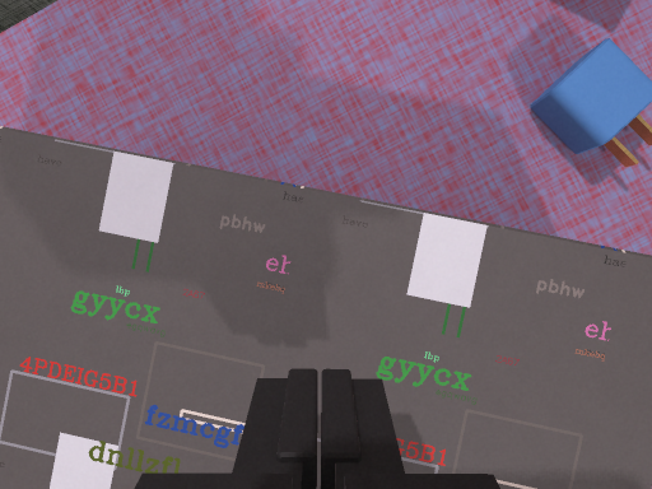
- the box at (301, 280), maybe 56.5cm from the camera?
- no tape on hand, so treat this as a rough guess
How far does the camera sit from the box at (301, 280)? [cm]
11.5
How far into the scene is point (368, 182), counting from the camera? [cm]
18.1
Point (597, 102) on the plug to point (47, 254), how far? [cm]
19.5
